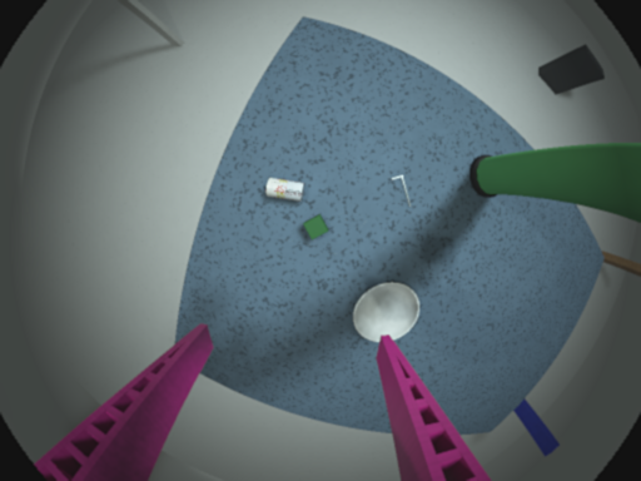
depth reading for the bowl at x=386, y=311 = 43.8cm
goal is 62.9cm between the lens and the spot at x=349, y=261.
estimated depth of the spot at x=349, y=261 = 42.3cm
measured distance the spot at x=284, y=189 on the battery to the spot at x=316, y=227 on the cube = 8.3cm
